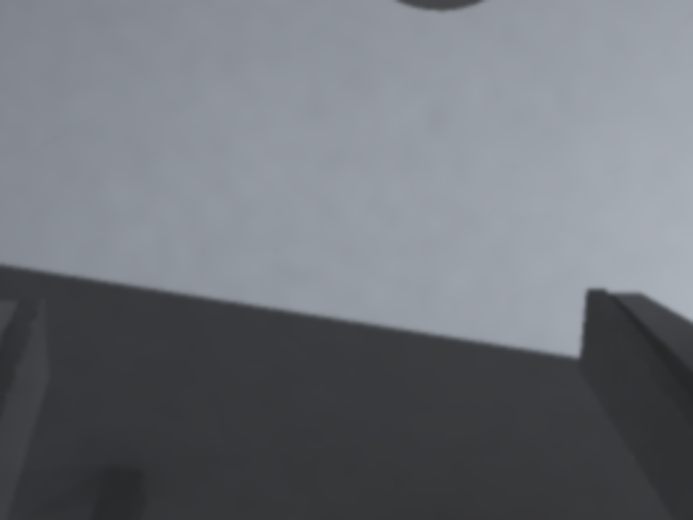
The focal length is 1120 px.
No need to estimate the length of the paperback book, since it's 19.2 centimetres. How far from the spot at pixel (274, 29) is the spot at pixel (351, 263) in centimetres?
10.4
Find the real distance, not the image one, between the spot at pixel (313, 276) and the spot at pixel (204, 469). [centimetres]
150.7
